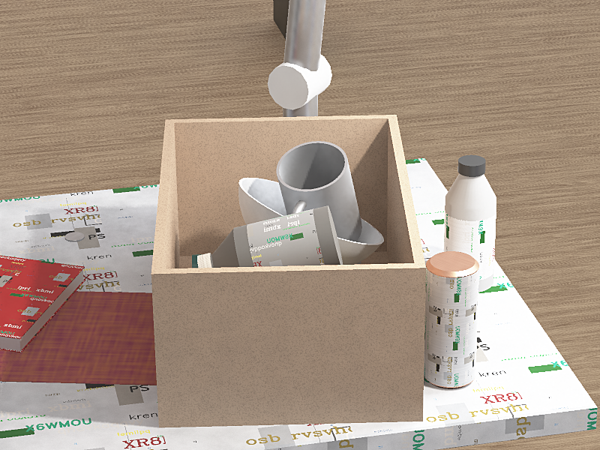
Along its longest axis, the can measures 14cm.
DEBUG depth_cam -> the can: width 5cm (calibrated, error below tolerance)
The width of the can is 5cm.
